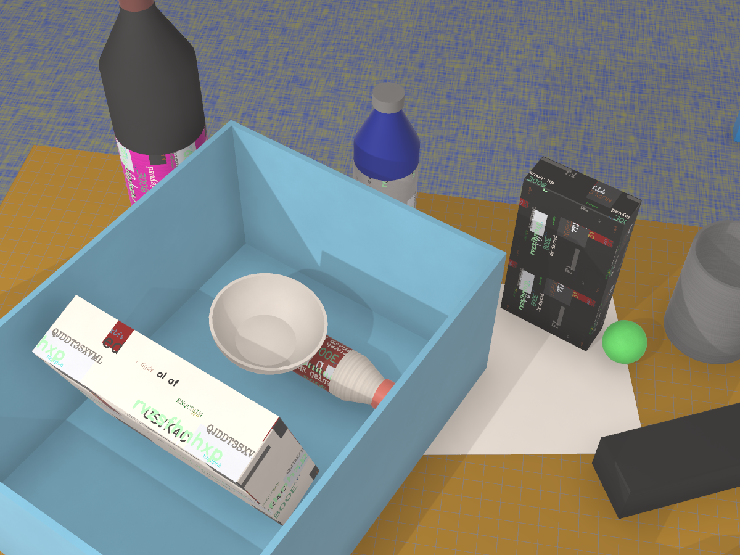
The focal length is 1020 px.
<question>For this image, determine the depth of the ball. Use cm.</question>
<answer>97.2 centimeters from the camera.</answer>
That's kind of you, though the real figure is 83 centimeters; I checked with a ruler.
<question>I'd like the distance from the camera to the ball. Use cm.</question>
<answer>83 centimeters, going by the figure you gave.</answer>
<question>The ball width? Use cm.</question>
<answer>3.5 centimeters wide.</answer>
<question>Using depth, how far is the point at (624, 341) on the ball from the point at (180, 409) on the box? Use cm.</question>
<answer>It comes to 37.2 centimeters.</answer>
